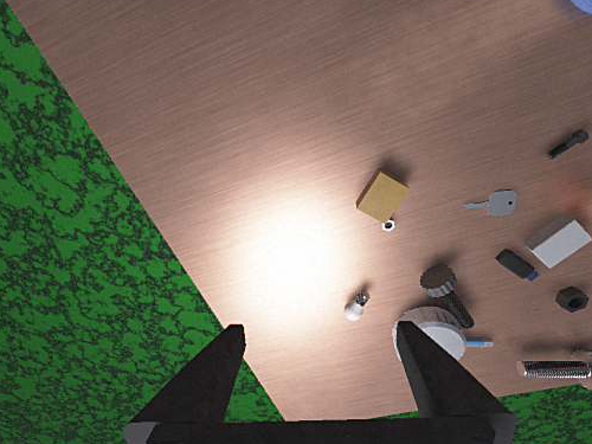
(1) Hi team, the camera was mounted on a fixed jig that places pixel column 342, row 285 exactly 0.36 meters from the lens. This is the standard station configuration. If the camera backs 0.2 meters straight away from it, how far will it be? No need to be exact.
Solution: 0.56 meters
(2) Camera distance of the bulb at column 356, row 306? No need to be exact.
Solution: 0.35 meters
